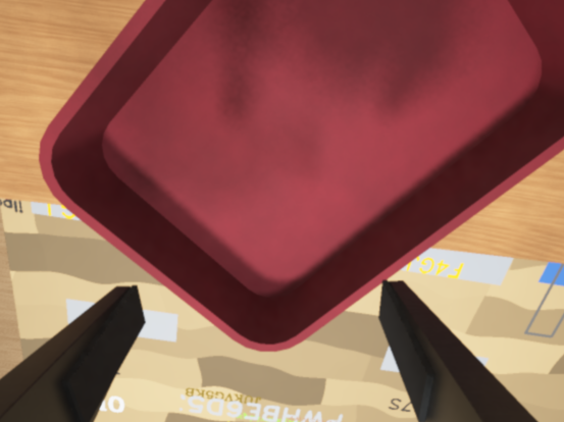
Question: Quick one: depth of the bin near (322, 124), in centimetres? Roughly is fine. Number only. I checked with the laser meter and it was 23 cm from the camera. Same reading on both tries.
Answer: 23

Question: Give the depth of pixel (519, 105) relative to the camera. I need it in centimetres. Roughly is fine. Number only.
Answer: 22

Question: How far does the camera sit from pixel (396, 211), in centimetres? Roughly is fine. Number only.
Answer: 25

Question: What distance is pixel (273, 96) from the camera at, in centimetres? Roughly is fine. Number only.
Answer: 22

